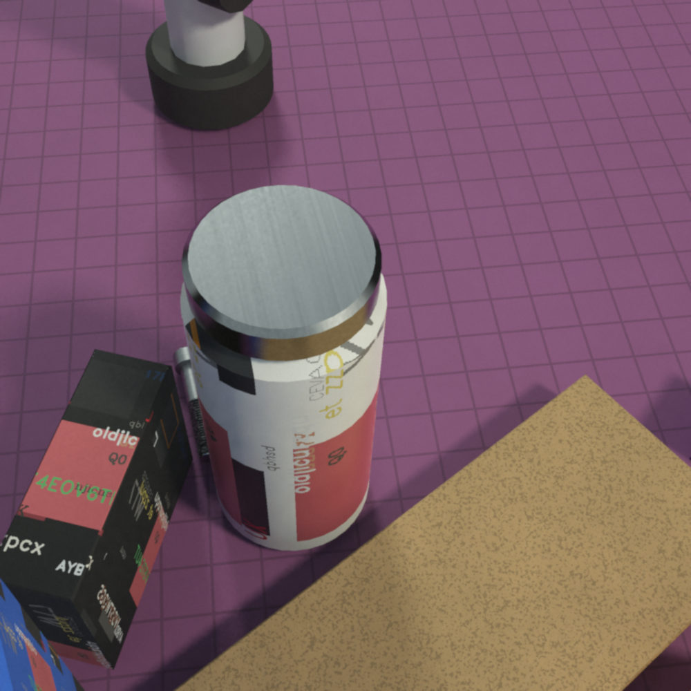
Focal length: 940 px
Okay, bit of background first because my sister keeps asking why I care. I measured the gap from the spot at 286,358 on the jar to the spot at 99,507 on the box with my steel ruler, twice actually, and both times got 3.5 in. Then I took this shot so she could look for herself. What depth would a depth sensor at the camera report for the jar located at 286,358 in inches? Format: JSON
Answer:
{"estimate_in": 10.2}
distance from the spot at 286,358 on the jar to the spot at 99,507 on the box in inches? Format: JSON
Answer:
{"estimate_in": 3.5}
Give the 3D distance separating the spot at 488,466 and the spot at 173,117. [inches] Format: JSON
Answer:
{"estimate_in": 10.2}
